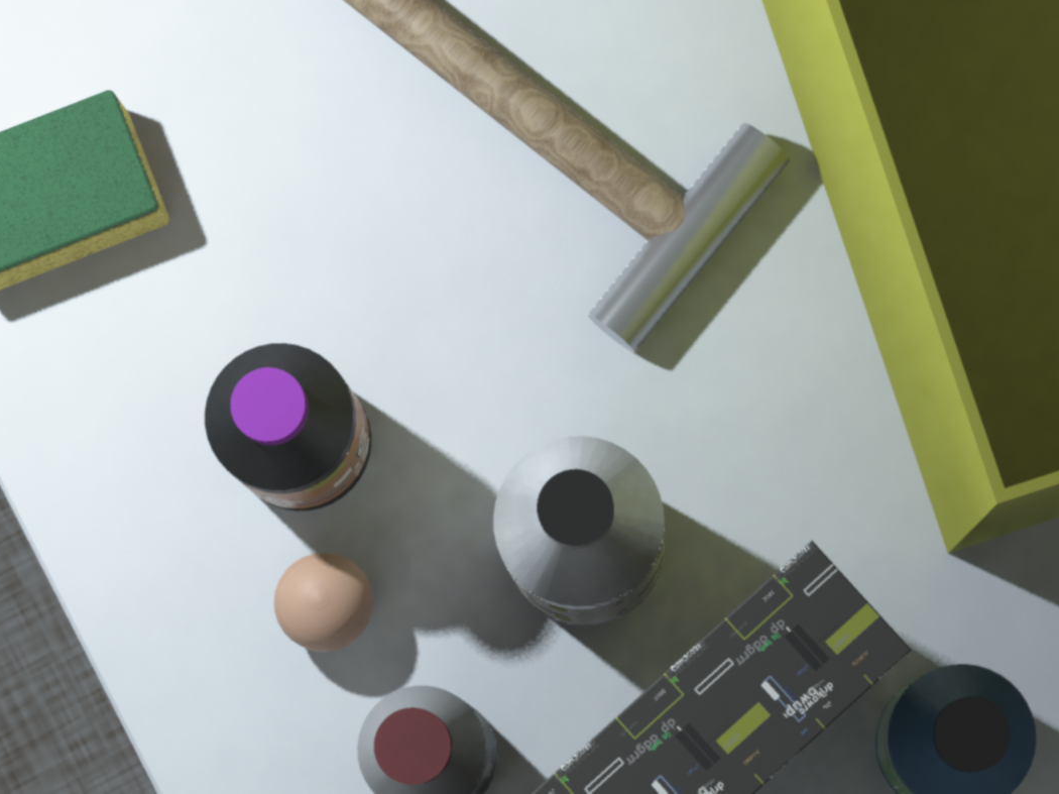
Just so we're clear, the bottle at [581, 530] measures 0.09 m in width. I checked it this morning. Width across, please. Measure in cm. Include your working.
Actual size: about 9.0 cm (given)
No estimate is needed, so the answer is 9.0 cm.
